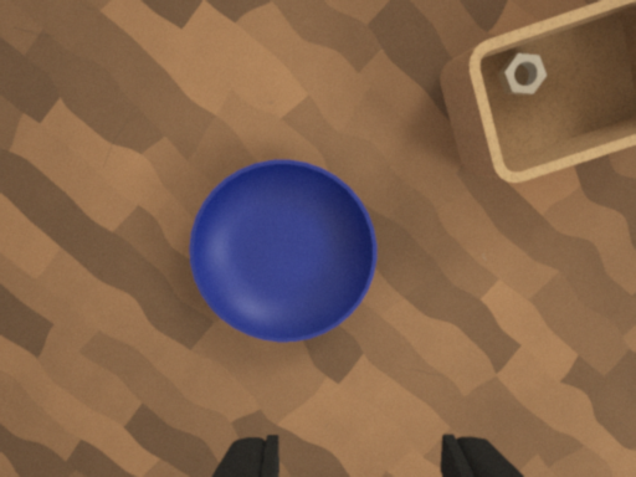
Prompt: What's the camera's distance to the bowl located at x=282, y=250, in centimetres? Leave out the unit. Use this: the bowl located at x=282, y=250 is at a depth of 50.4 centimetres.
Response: 50.4

